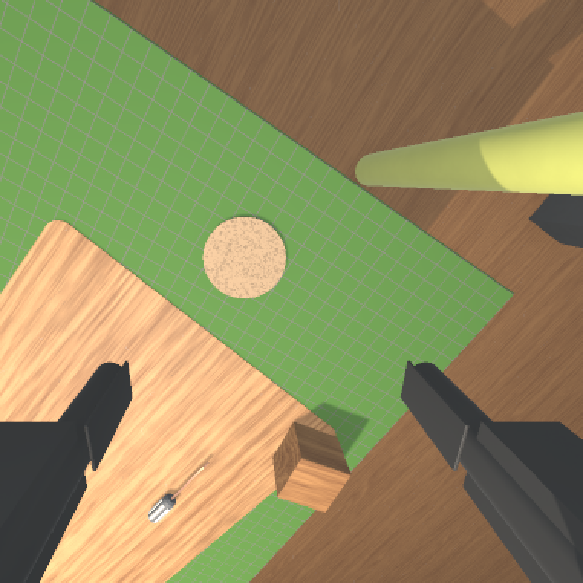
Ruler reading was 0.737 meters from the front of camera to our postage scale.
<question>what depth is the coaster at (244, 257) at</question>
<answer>0.361 meters</answer>
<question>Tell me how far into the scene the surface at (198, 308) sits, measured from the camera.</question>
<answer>0.373 meters</answer>
